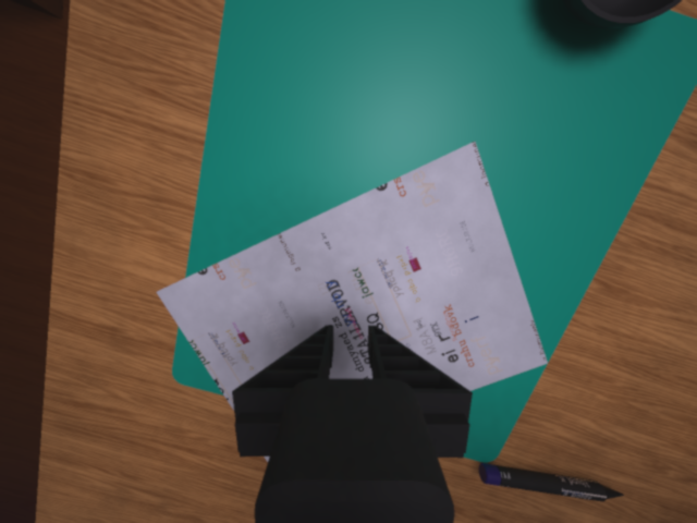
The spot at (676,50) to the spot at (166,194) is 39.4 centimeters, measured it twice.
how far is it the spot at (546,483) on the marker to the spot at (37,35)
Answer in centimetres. 161.9 cm.
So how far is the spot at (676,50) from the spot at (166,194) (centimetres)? 39.4 cm.
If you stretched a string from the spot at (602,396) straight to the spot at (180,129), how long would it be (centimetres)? 44.4 cm.
